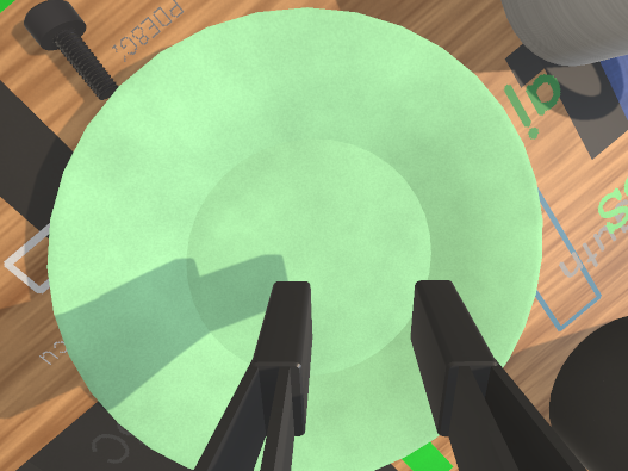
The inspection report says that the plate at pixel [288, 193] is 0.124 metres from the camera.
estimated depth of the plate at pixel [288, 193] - 0.124 metres
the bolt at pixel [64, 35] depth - 0.101 metres
